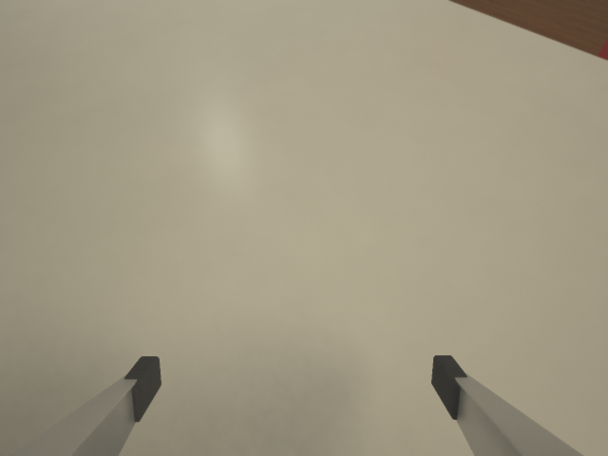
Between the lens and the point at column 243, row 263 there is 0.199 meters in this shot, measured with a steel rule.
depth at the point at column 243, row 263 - 0.199 meters.
